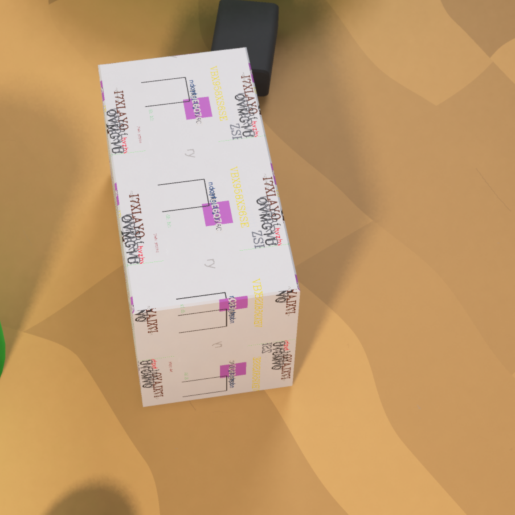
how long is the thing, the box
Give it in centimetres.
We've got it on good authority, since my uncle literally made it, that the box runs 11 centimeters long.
11
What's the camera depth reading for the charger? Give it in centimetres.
51.2
